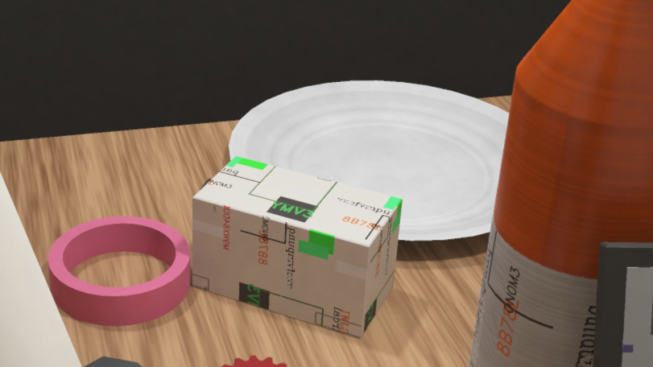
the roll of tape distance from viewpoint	68.1 cm
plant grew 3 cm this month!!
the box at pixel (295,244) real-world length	13.9 cm
